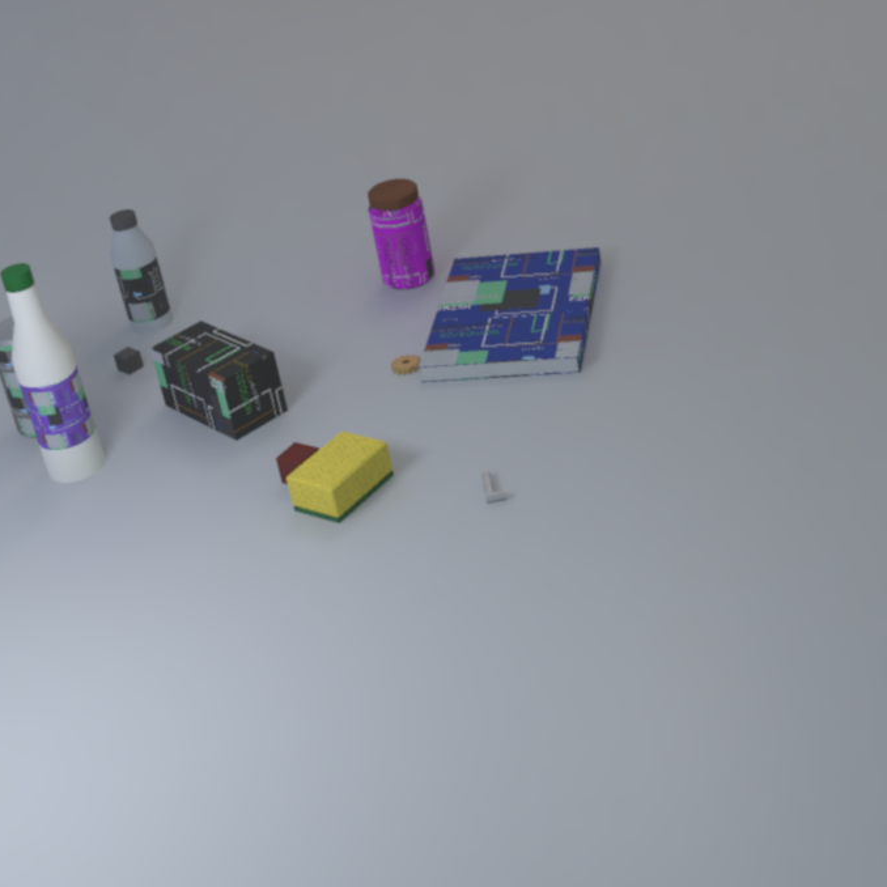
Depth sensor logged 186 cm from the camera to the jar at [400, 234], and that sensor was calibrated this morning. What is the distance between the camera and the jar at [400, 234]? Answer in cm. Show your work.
Distance from the camera ≈ 186.0 cm (as stated)
There's nothing to calculate: the depth is 186.0 cm.
